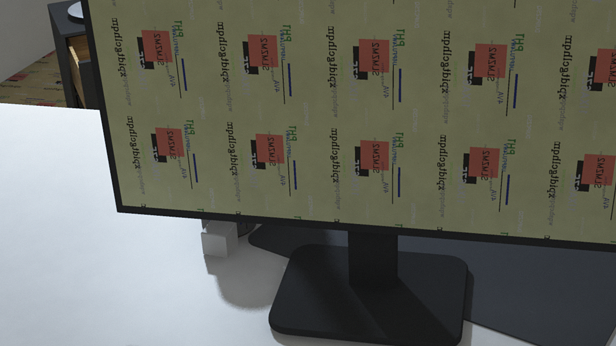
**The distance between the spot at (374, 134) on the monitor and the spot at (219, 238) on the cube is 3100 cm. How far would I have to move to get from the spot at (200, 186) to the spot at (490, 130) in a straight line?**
Roughly 33.5 cm

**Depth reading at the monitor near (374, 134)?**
Roughly 98.4 cm

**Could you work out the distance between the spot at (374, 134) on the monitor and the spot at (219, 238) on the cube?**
That 3100 cm doesn't fit this picture. I'd estimate 28.8 cm.

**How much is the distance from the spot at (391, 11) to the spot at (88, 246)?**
Roughly 54.5 cm

